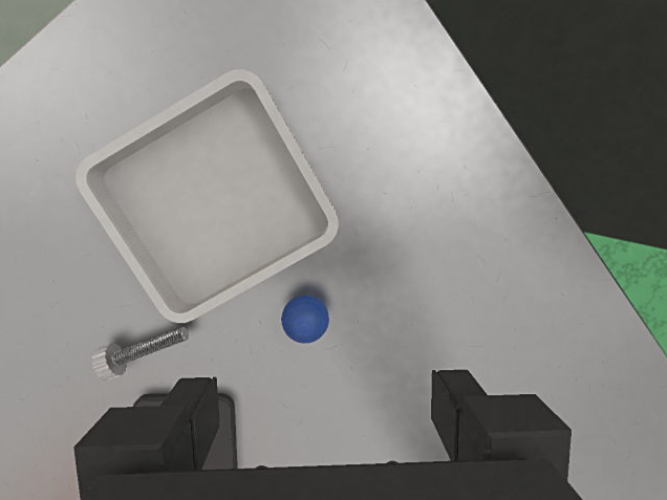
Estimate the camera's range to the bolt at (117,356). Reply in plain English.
The camera is 11.6 inches from the bolt at (117,356).

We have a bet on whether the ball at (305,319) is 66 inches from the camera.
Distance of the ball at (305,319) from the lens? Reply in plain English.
Estimated at 10.9 inches.

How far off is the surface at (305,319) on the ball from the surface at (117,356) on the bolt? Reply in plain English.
About 5.3 inches.

